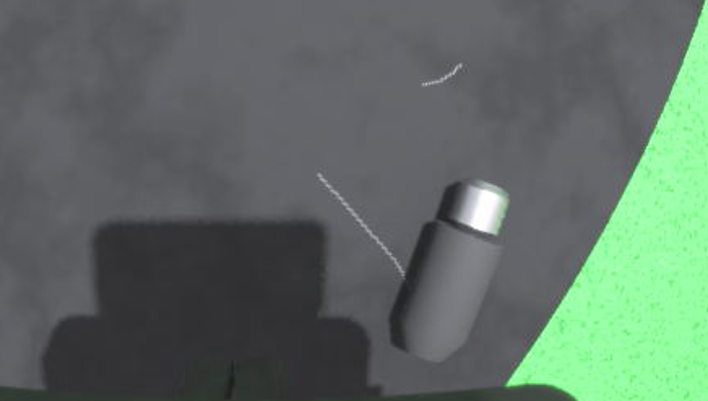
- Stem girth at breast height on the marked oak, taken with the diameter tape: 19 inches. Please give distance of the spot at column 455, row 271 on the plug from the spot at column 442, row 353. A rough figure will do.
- 1 inch
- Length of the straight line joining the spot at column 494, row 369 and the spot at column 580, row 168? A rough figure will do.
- 3 inches
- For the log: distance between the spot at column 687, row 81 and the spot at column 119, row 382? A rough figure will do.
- 8 inches
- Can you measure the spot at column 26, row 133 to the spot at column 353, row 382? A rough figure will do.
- 5 inches
